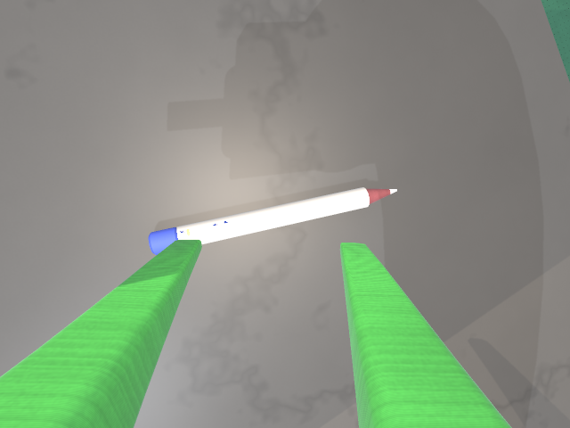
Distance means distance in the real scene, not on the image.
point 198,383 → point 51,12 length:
18 cm
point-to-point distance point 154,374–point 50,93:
14 cm
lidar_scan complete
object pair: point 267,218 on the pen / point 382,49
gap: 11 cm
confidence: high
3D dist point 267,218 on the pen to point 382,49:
11 cm
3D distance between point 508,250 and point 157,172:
20 cm
